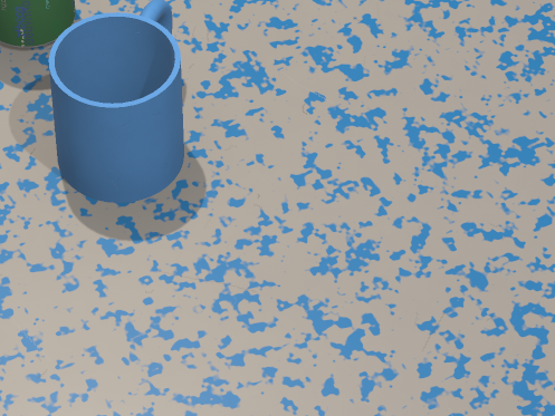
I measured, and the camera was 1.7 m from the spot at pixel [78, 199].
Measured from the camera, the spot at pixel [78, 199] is 1.7 m away.
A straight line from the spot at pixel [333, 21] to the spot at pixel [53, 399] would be 0.37 m long.
